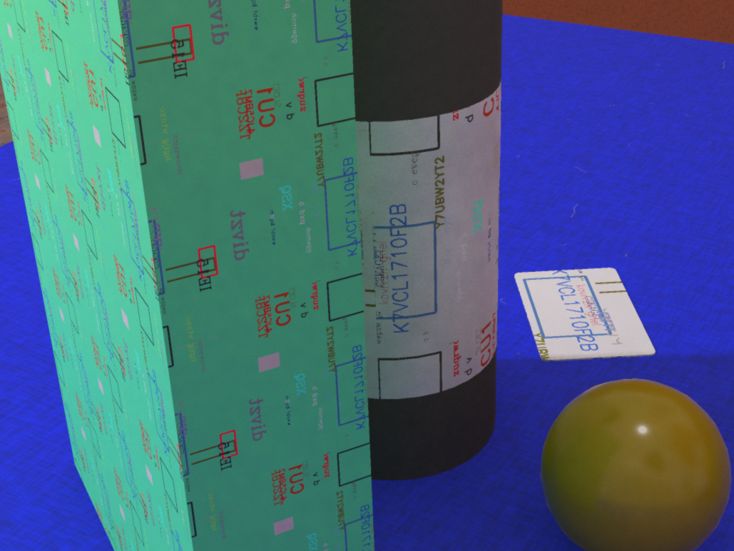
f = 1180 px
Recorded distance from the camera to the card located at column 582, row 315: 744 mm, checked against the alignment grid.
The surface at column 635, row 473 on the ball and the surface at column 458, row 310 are 120 mm apart.
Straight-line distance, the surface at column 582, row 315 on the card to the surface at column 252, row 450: 402 mm.
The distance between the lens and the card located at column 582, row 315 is 744 mm.
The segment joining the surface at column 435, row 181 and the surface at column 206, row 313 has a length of 203 mm.
